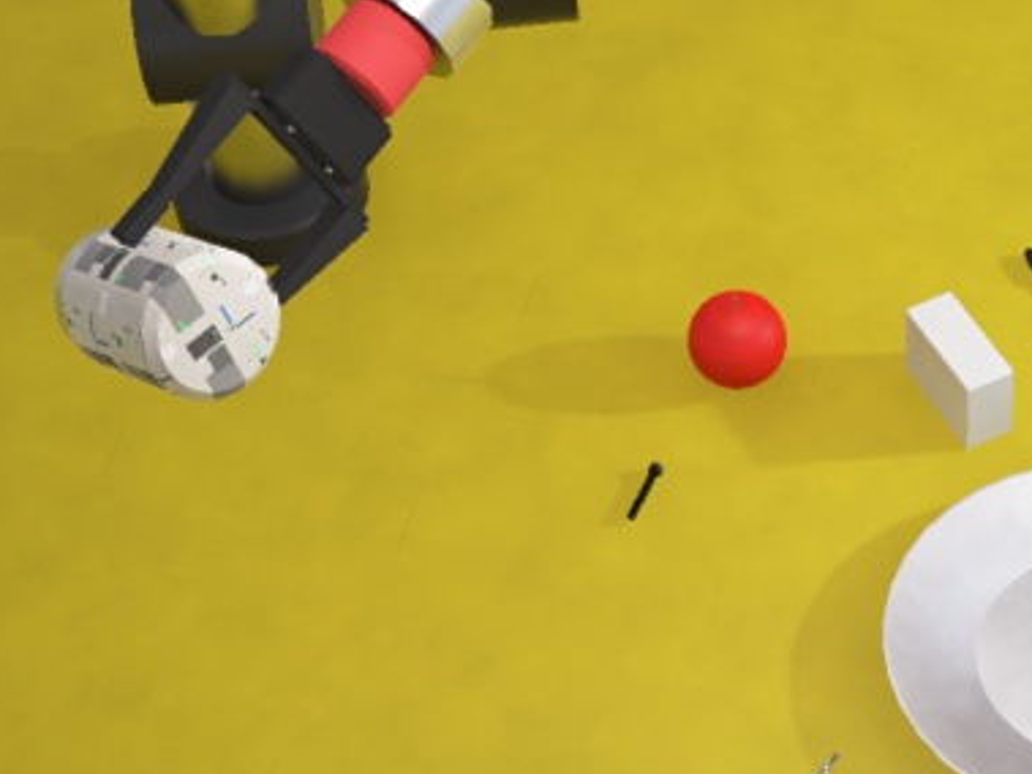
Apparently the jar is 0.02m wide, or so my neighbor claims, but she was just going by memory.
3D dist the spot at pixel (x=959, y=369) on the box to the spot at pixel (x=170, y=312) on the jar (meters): 0.53
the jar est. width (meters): 0.08
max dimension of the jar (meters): 0.12
